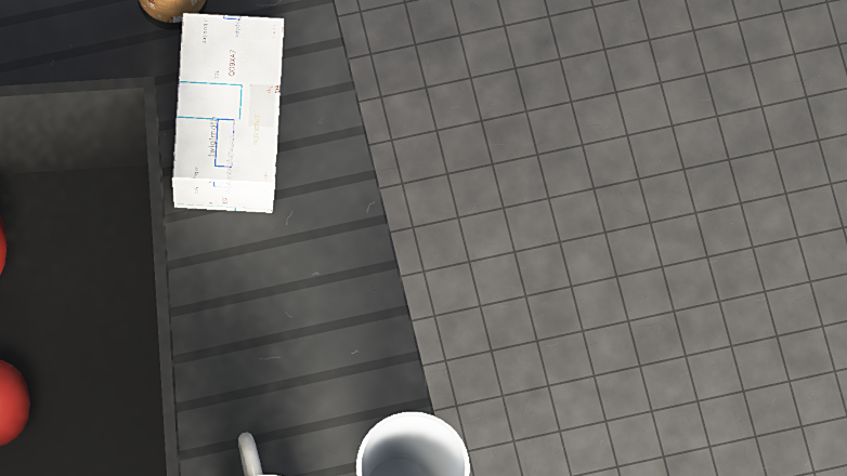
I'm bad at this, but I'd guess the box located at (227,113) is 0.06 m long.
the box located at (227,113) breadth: 0.07 m
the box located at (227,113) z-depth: 1.4 m
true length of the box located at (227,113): 0.14 m
